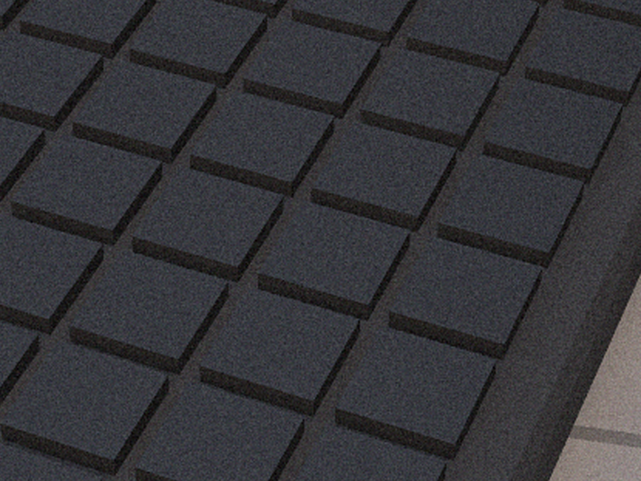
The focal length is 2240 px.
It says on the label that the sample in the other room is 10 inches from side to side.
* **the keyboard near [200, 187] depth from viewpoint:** 12 inches
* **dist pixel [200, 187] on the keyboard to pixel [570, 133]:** 2 inches
